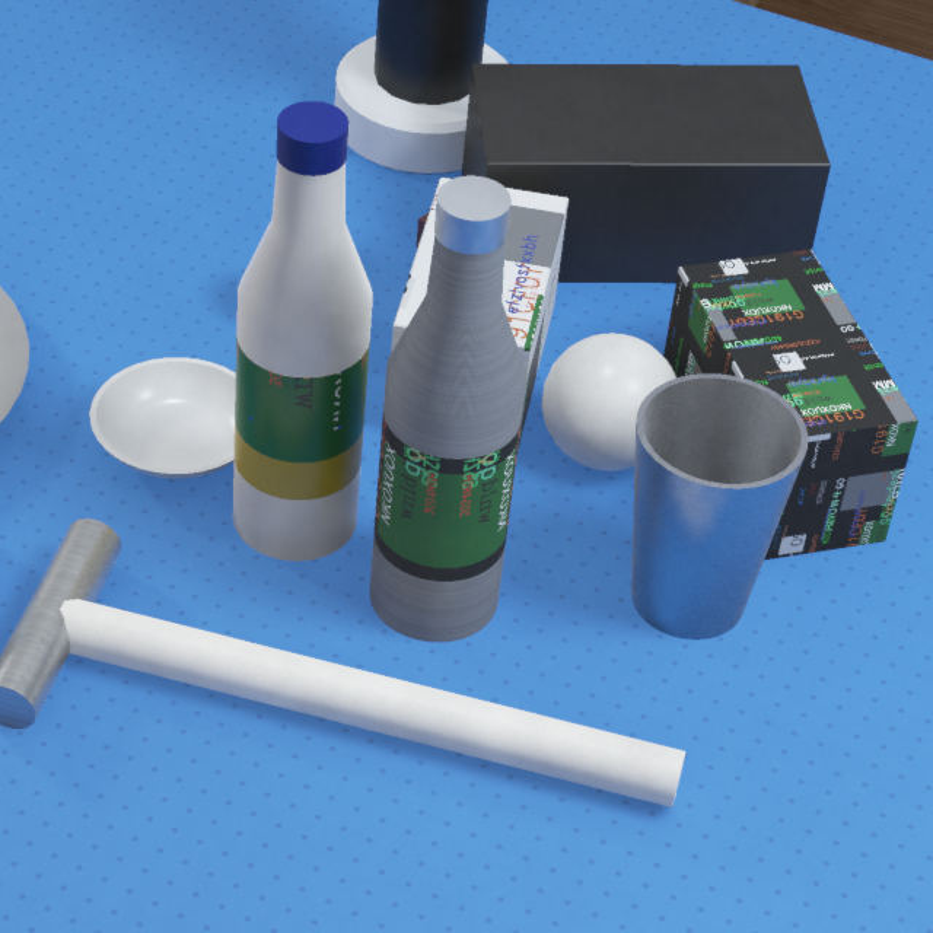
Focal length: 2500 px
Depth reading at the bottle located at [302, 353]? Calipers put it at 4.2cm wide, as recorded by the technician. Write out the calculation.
Physical size ≈ 4.2 cm (from the question)
Opposite edges: (236, 328), (369, 333)
Size in pixels = sqrt((369 - 236)^2 + (333 - 328)^2) = 133 px
Depth = focal length * physical size / size in pixels = 2500 * 4.2 / 133 = 78.9 cm
